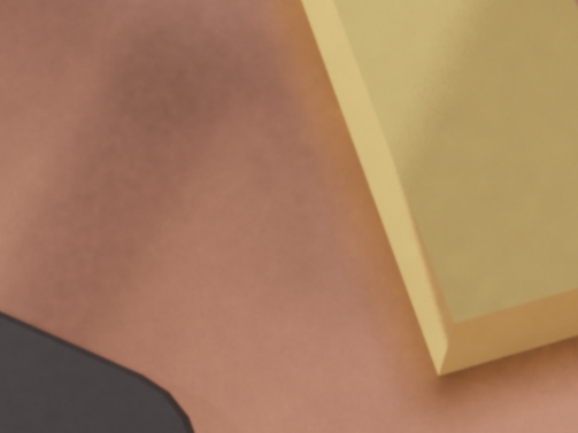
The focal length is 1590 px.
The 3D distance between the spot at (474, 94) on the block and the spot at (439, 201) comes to 31 millimeters.
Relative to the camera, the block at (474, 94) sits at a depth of 390 millimeters.
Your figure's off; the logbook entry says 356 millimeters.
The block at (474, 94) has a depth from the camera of 356 millimeters.
